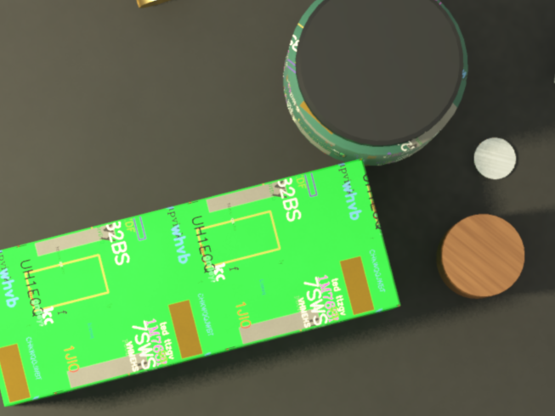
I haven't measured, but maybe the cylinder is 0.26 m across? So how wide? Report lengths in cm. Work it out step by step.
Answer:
Distance ≈ 175.6 cm
Edges: (440, 276), (519, 237)
Apparent span = √((519 − 440)² + (276 − 237)²) = 88 px
Focal length ≈ 3660 px
Actual span = distance × apparent span / focal length = 175.6 × 88 / 3660 = 4.2 cm
